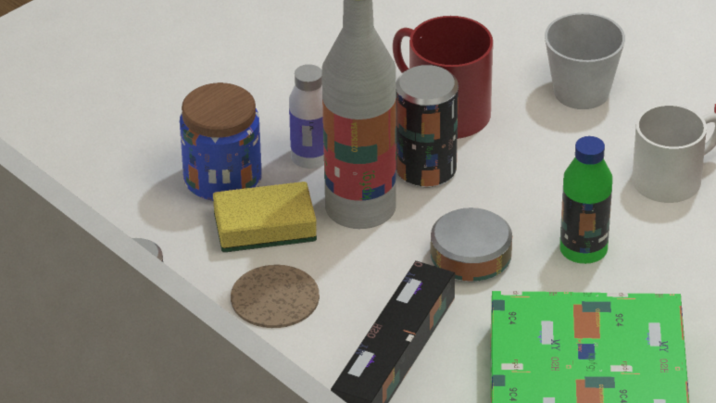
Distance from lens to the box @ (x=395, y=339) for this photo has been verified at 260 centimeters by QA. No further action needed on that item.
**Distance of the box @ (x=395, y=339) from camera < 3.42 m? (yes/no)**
yes

